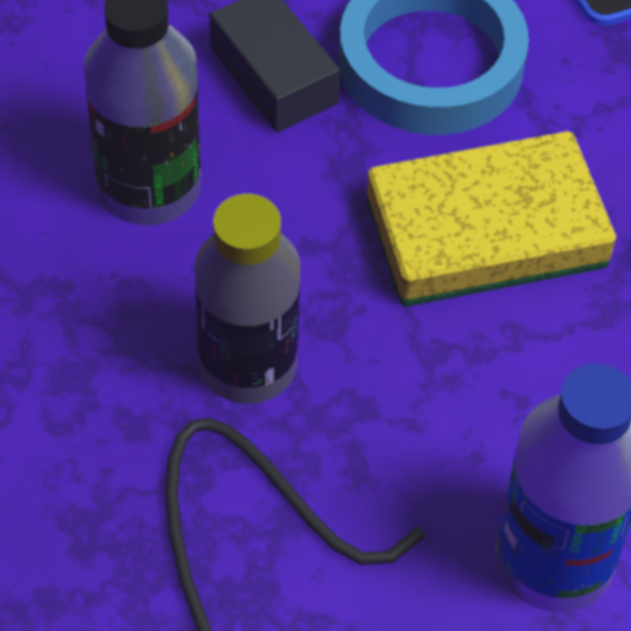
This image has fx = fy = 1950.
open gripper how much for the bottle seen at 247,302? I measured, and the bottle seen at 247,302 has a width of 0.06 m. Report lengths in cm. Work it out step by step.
Actual size: about 6.0 cm (from the question)
So the width is 6.0 cm.
